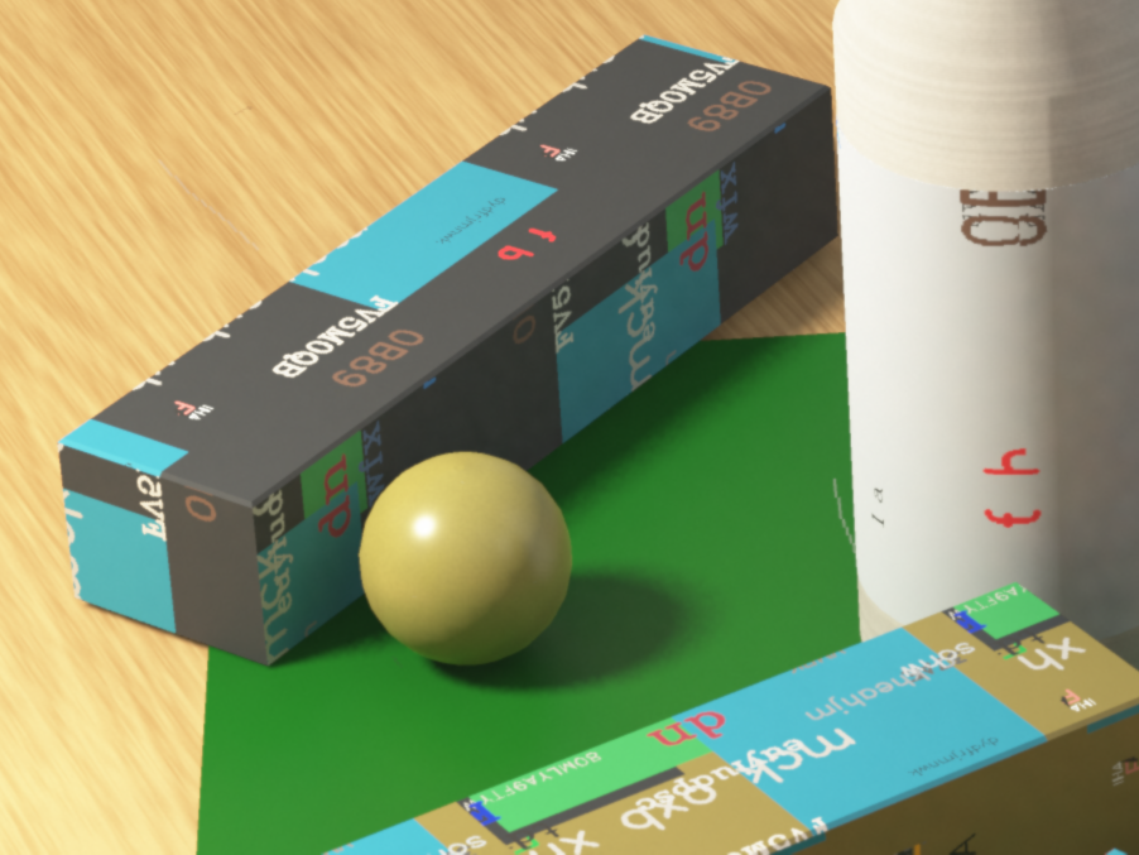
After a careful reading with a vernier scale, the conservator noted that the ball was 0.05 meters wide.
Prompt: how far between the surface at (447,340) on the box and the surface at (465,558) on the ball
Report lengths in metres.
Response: about 0.09 meters

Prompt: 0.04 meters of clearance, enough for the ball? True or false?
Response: false

